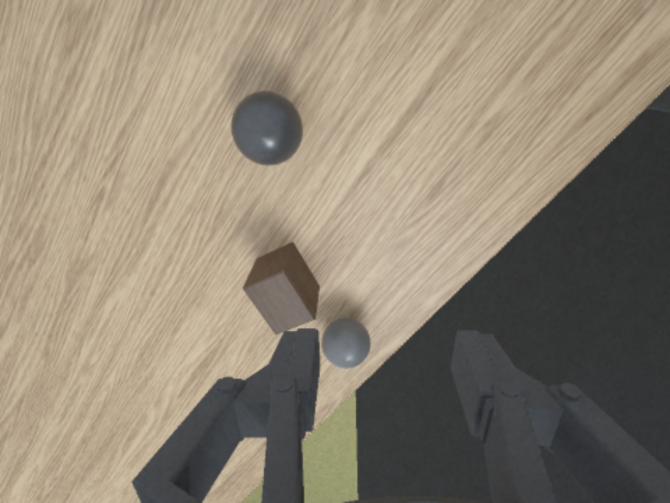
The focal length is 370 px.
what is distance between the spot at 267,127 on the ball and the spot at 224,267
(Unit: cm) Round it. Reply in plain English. Roughly 13 cm in a straight line.
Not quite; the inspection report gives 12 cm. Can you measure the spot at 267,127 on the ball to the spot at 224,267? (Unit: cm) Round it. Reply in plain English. I get 12 cm.
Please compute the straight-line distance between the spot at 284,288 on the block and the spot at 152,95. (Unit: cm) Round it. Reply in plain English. 14 cm
